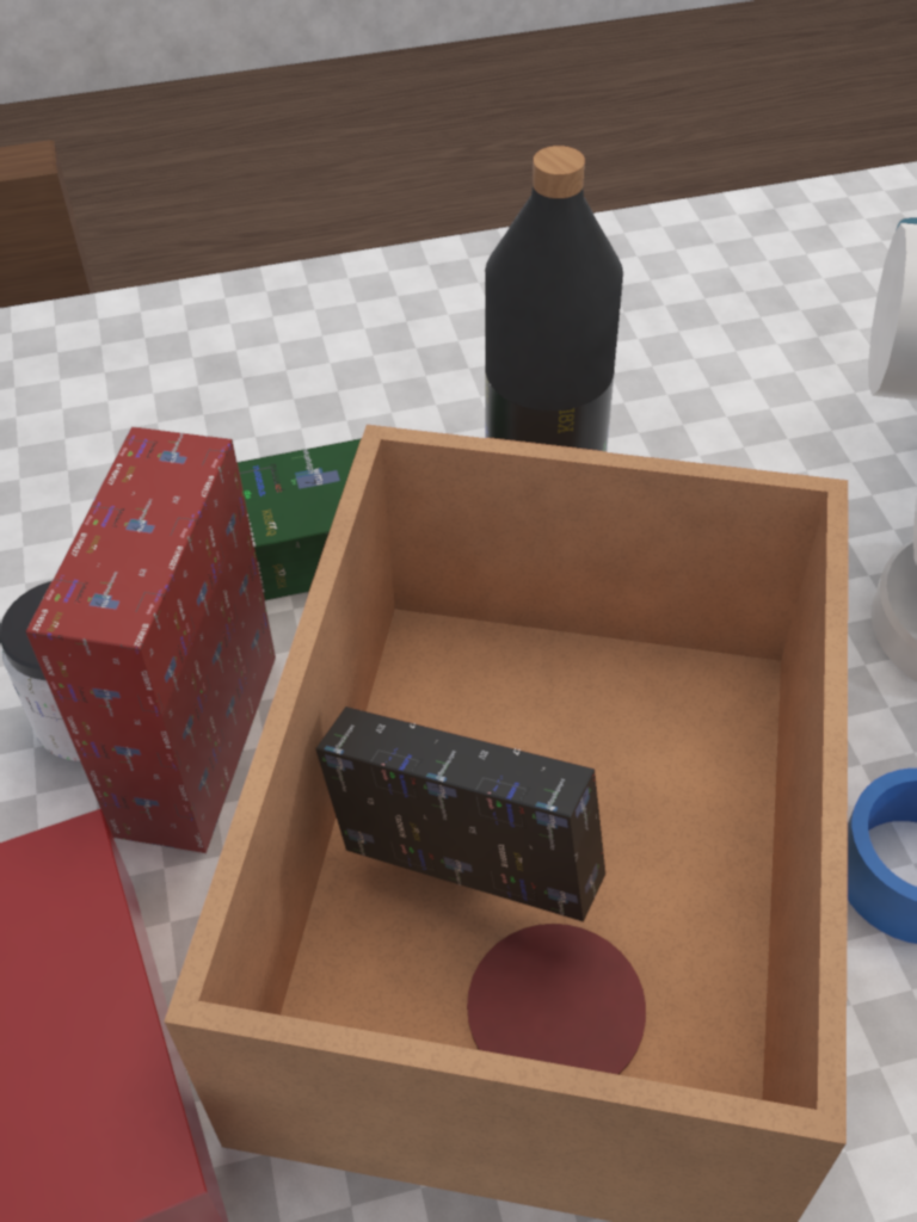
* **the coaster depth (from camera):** 77.6 centimetres
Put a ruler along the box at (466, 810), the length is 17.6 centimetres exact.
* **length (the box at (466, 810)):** 17.6 centimetres
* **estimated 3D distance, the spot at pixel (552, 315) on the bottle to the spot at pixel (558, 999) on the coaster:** 43.9 centimetres
